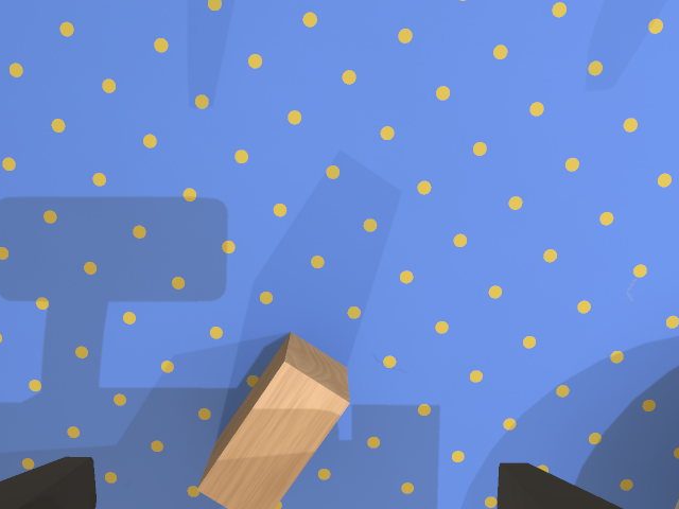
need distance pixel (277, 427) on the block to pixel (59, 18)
Looks like 12.8 cm.

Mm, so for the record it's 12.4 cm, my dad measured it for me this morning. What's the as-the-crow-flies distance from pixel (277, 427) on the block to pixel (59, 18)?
I get 12.4 cm.

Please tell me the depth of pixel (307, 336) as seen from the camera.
The camera is 16.5 cm from pixel (307, 336).

